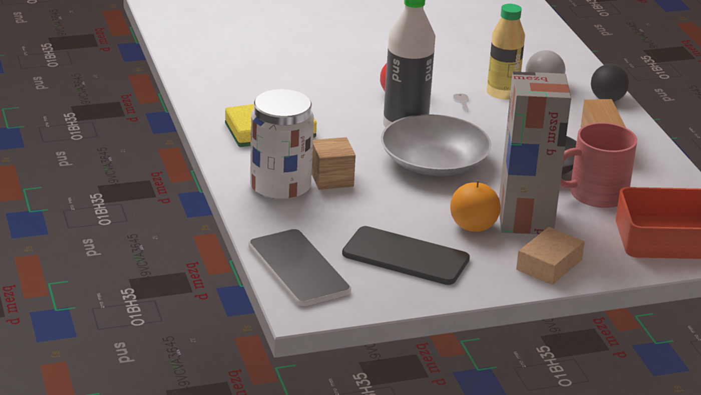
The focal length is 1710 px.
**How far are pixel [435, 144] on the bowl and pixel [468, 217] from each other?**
About 0.24 meters

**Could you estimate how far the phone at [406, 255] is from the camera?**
About 2.16 meters

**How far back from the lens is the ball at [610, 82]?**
About 2.52 meters

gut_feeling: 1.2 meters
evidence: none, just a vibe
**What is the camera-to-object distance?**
About 2.52 meters

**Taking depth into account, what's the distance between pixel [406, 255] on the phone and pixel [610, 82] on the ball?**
About 0.53 meters

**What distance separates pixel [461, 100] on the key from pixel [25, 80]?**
About 1.95 meters

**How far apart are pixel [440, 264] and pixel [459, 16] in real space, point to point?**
About 0.75 meters

